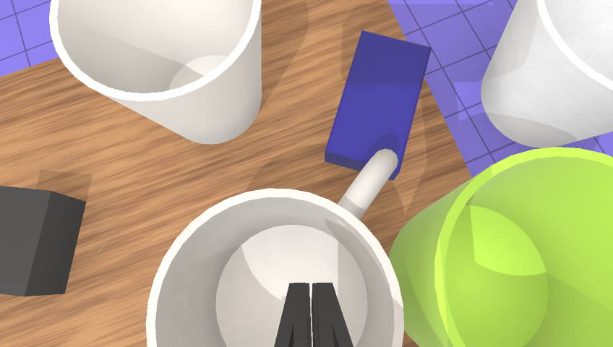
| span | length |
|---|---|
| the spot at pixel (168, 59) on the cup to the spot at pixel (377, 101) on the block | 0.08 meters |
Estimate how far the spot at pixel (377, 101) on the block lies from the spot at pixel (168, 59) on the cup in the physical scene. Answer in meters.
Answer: 0.08 meters
